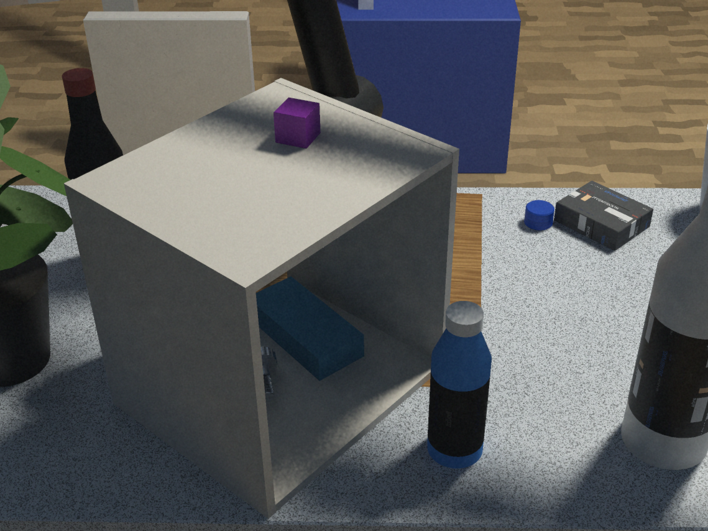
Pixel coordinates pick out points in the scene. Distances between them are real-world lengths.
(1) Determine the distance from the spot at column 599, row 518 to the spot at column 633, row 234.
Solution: 16.3 in
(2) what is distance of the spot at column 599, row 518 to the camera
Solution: 31.6 in
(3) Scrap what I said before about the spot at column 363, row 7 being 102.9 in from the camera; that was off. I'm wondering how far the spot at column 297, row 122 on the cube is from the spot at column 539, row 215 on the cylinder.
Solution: 16.6 in
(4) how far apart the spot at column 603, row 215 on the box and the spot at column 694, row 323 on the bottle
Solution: 15 in
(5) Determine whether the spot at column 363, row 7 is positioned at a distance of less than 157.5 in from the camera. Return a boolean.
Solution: true
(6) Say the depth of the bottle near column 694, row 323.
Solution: 29.4 in
